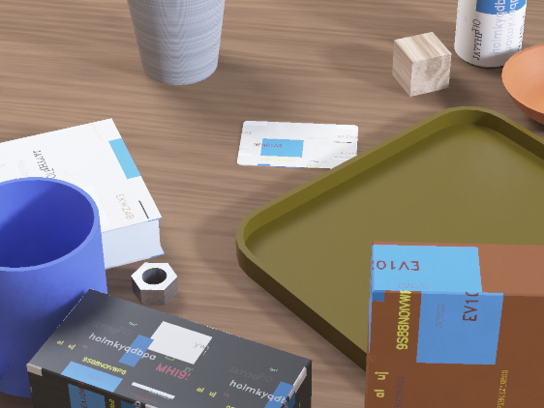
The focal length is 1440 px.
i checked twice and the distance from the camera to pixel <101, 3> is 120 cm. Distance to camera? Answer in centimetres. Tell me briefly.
Depth: 120 centimeters.

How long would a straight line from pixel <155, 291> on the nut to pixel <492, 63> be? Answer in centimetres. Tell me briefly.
It comes to 35.9 centimeters.

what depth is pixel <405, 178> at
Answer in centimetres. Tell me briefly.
The depth is 100.9 centimeters.

